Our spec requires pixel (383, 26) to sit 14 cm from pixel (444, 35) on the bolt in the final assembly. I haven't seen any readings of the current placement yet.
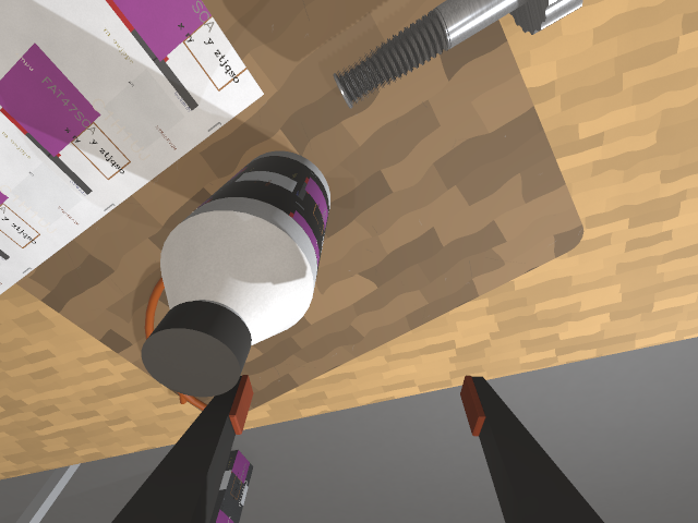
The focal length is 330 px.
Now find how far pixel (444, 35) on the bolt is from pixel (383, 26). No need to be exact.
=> 4 cm.
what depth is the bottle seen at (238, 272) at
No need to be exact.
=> 12 cm.
